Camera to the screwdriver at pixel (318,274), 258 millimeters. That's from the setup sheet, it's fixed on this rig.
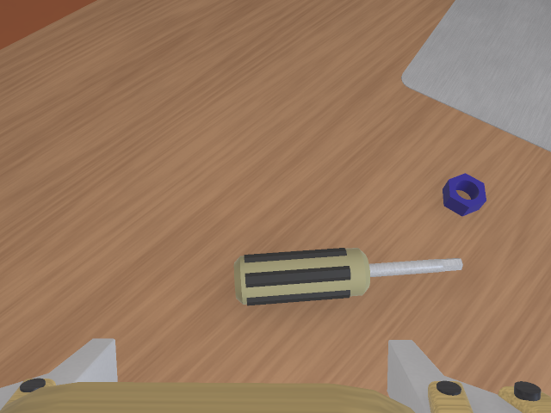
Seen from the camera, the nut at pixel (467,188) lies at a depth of 320 millimeters.
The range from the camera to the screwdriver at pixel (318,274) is 258 millimeters.
